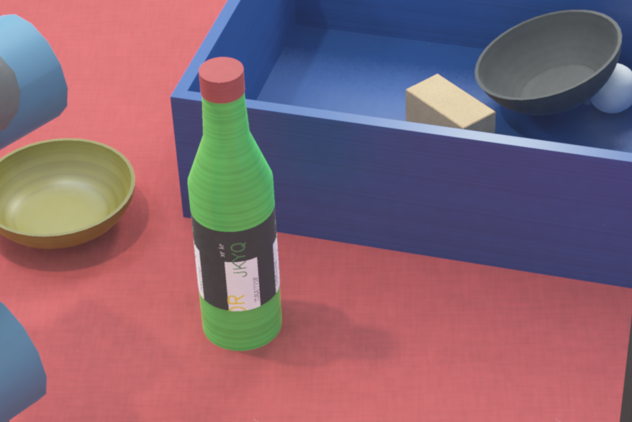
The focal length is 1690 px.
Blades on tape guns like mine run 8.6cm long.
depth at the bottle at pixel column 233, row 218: 117.1cm
